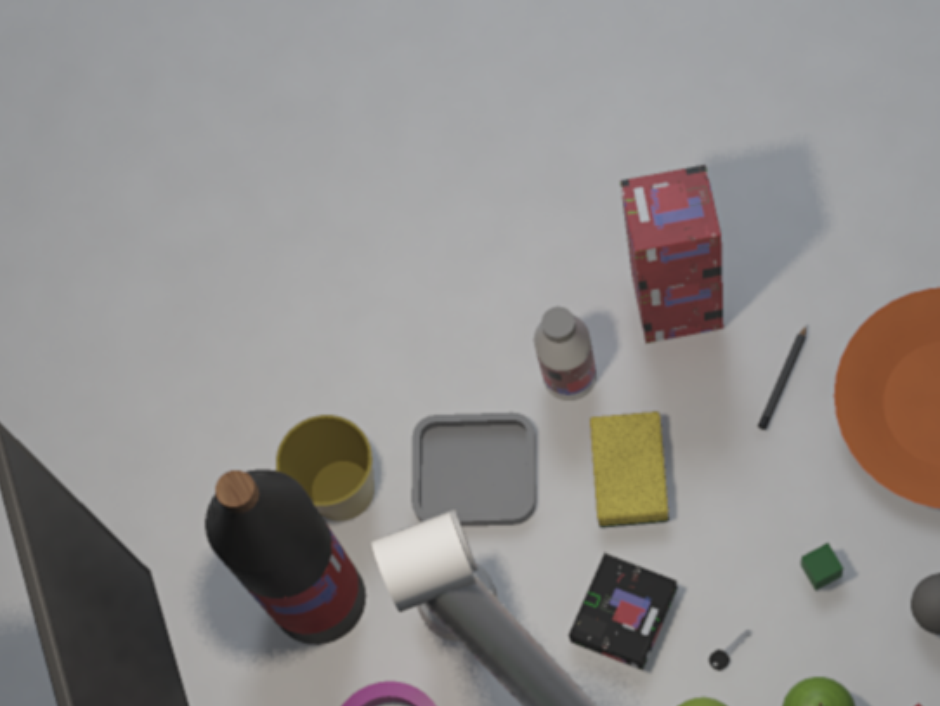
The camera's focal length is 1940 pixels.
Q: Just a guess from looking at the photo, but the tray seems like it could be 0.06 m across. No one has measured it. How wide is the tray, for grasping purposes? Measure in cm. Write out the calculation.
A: Distance ≈ 182.2 cm
Edge pixels: (411, 470), (535, 470)
Size in the image = 535 - 411 = 124 px
True size = distance × size in the image / focal length = 182.2 × 124 / 1940 = 11.6 cm
